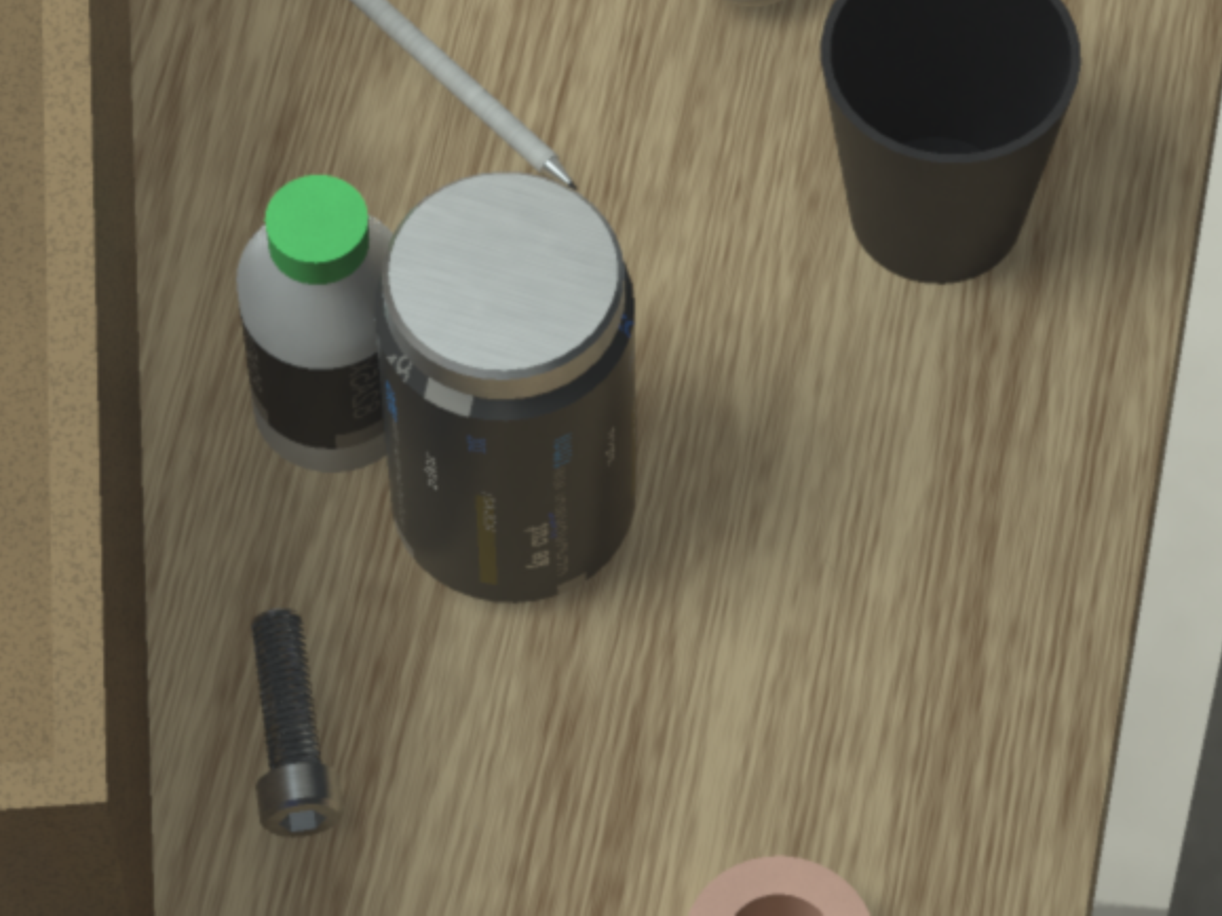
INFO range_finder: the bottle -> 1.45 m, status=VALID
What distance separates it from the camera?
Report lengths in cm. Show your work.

Depth = 145.0 cm (from the question)
So the depth is 145.0 cm.
